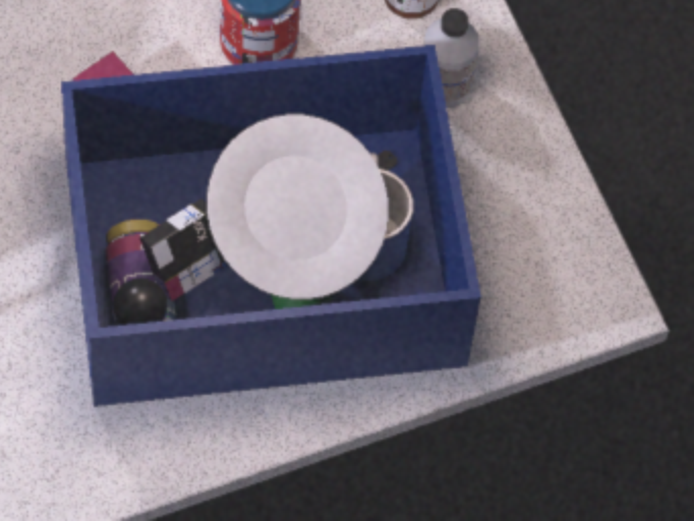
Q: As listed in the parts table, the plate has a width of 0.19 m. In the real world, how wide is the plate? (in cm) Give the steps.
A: Physical span = 19.0 cm, as given
Answer: 19.0 cm
